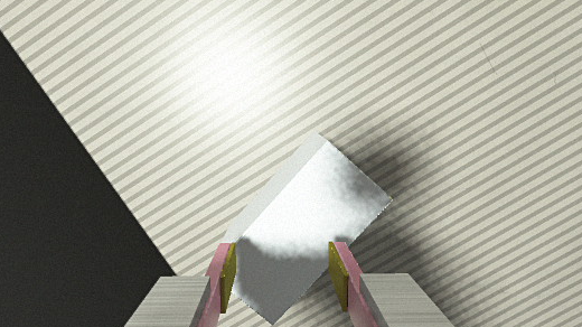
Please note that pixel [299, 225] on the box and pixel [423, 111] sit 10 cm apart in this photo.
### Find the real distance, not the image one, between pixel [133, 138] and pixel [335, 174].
Approximately 11.6 cm.

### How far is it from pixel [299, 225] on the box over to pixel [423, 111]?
10 cm.

